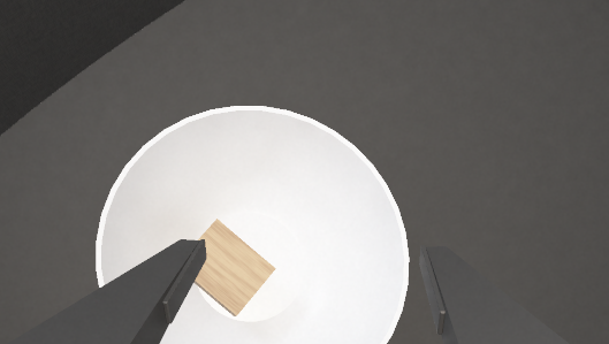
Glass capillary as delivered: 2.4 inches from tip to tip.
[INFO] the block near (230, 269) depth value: 10.8 inches
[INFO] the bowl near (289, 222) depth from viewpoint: 12.8 inches
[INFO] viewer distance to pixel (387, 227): 11.4 inches
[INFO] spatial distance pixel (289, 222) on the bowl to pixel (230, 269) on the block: 2.5 inches
